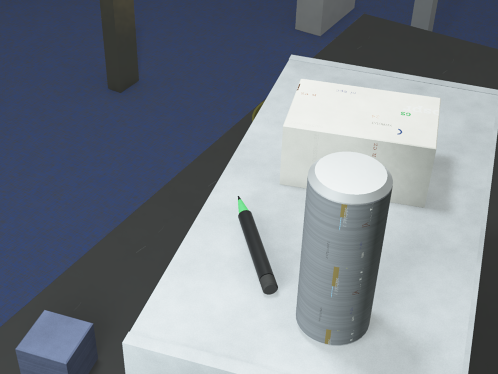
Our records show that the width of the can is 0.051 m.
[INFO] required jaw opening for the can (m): 0.051
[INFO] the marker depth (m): 0.611
